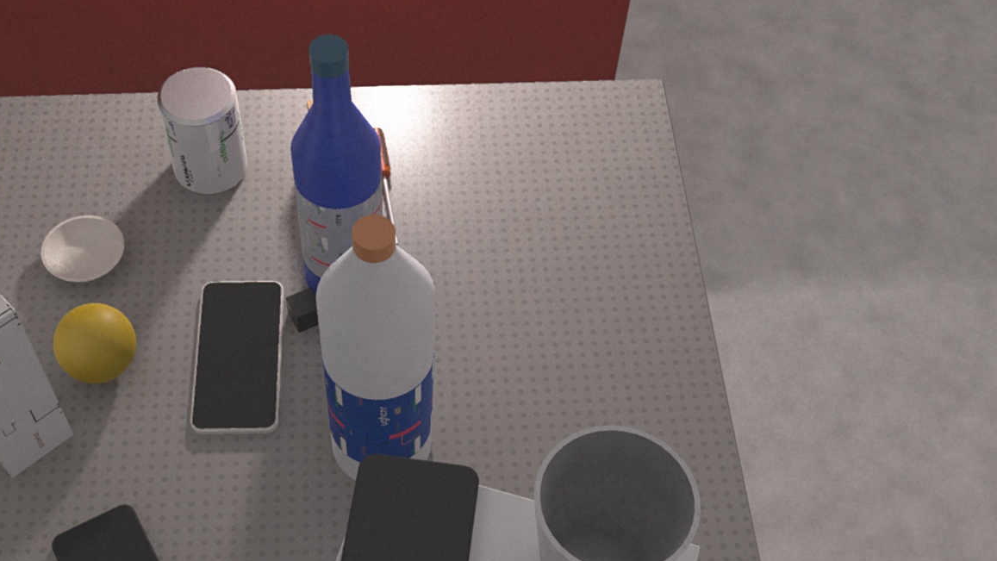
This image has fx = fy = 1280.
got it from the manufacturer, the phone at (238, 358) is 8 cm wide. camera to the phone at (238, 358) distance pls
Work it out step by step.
Actual size ≈ 8.0 cm (your figure)
Edge pixels: (195, 355), (280, 359)
Size in the image = √((280 - 195)² + (359 - 355)²) = 85 px
Distance = focal length · actual size / size in the image = 1280 · 8.0 / 85 = 120.5 cm
